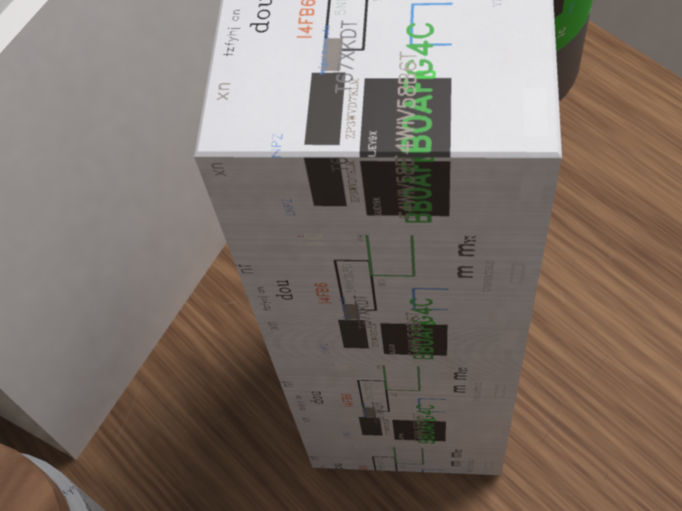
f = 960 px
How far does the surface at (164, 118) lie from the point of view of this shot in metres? 0.328
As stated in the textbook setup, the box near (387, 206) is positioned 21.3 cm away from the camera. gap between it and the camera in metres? 0.213
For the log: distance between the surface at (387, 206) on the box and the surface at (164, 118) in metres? 0.167
